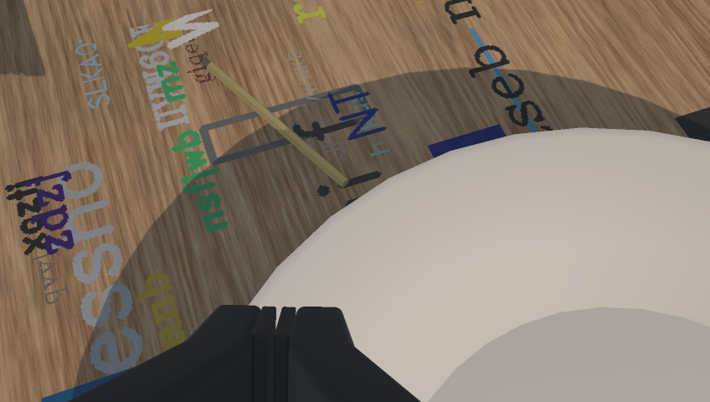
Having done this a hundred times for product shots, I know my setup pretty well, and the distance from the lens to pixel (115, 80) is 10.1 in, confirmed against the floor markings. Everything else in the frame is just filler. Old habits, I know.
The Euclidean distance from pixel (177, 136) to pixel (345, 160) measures 2.3 in.
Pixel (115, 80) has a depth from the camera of 10.1 in.
